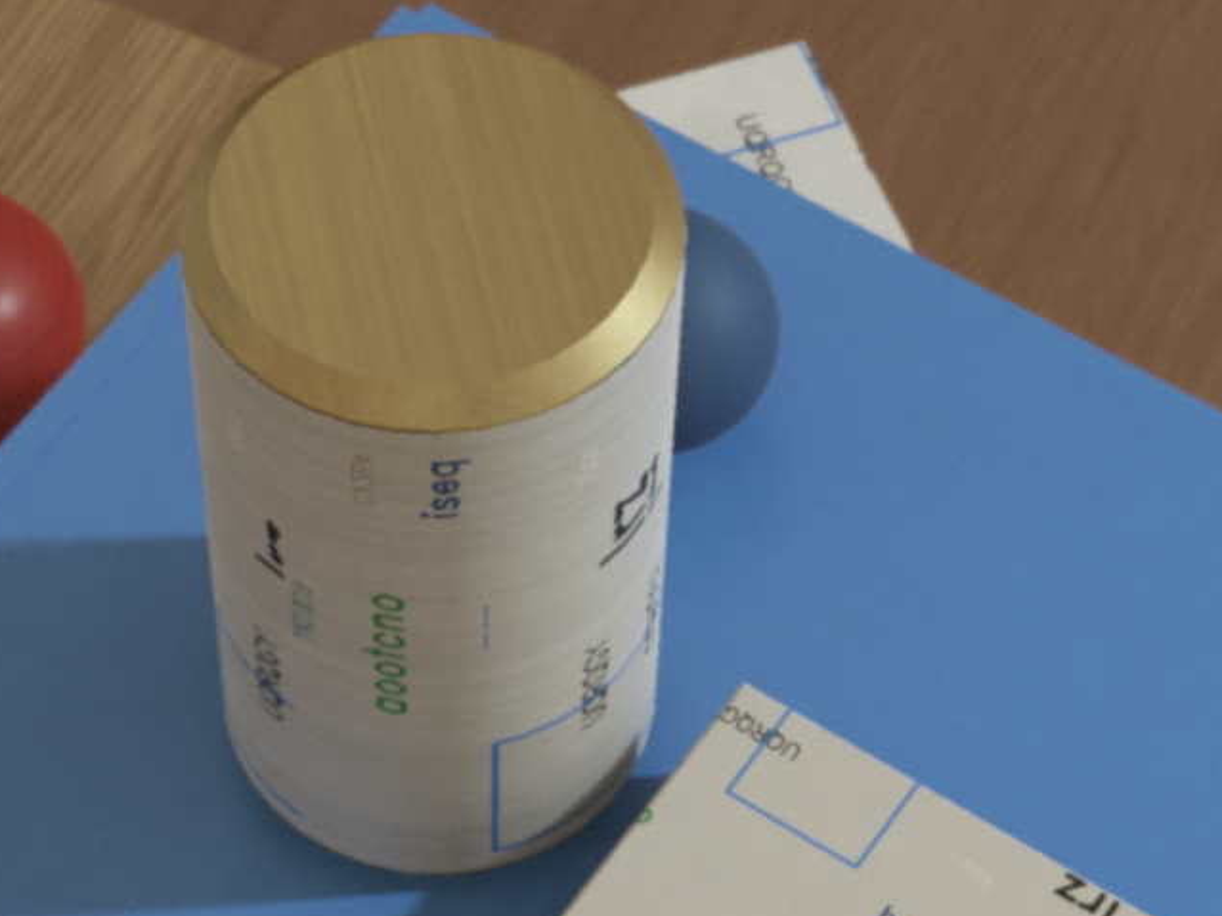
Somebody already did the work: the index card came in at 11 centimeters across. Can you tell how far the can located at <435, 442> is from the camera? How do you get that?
True size ≈ 6.4 cm
Edge pixels: (204, 476), (672, 430)
Apparent size = sqrt((672 - 204)^2 + (476 - 430)^2) = 470 px
Focal length ≈ 4050 px
Distance = focal length * true size / apparent size = 4050 * 6.4 / 470 = 55.1 cm
